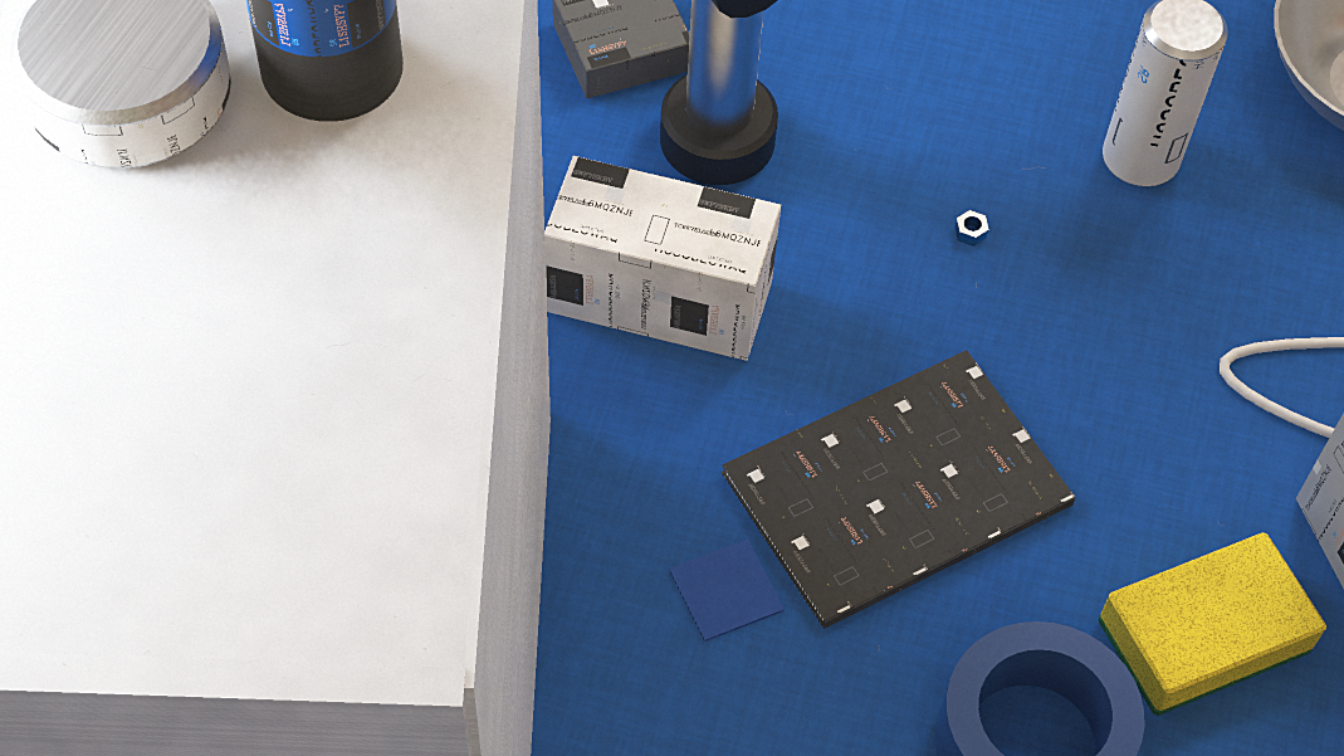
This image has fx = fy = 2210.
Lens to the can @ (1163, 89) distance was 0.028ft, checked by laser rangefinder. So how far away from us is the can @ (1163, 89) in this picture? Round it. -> Roughly 5ft. The 0.028ft figure must have the wrong number or unit.
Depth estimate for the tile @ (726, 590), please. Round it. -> Roughly 4ft from the viewpoint.
